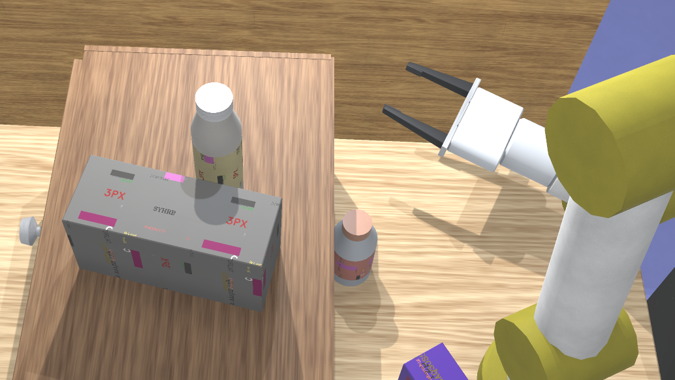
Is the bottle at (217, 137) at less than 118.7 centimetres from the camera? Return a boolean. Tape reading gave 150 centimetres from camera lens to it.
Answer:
False
